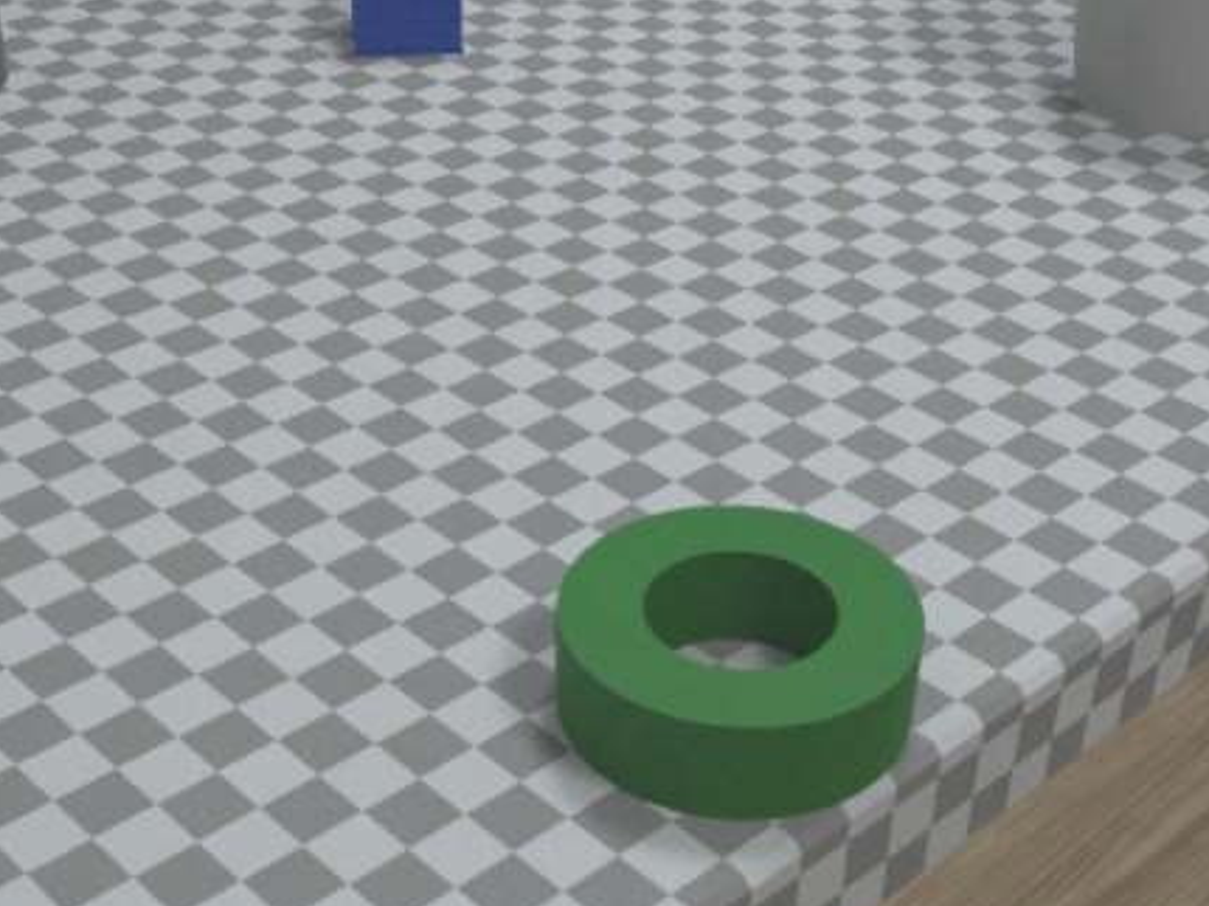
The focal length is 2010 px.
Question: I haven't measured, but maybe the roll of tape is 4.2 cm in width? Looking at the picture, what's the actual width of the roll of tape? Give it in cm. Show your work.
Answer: Distance ≈ 31.7 cm
Edges: (558, 662), (917, 662)
Apparent span = 917 - 558 = 359 px
True span = distance × apparent span / focal length = 31.7 × 359 / 2010 = 5.7 cm
